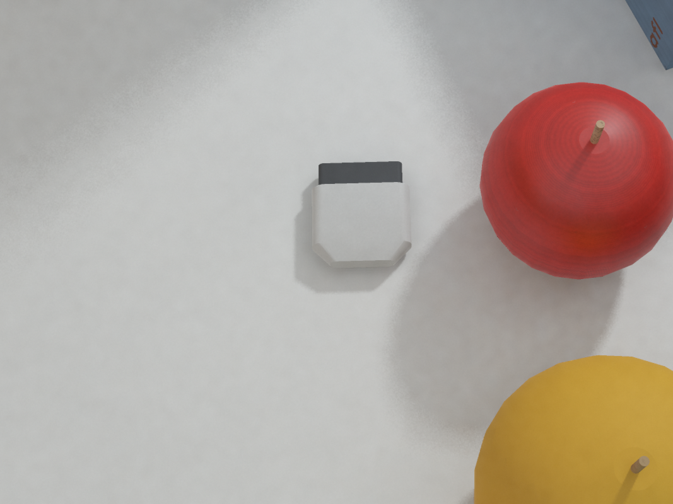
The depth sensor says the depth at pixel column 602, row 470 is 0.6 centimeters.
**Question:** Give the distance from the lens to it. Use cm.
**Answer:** About 28 centimeters, going by the photo. Is 0.6 centimeters a typo?

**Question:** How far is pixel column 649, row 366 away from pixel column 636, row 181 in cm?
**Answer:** They're about 5.6 centimeters apart.

